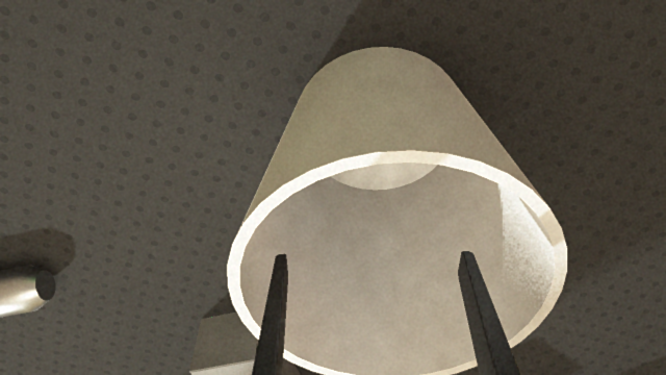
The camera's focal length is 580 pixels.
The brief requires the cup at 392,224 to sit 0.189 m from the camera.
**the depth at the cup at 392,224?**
About 0.206 m.

